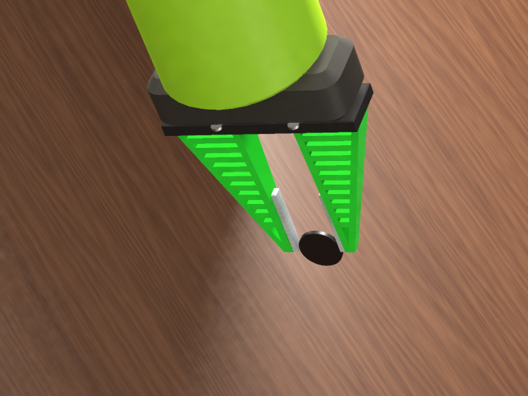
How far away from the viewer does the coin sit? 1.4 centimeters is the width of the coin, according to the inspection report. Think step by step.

True size = 1.4 cm (your figure)
Opposite edges: (301, 238), (341, 258)
Size in the image = √((341 - 301)² + (258 - 238)²) = 45 px
Focal length ≈ 2170 px
Depth = focal length · true size / size in the image = 2170 · 1.4 / 45 = 67.5 cm
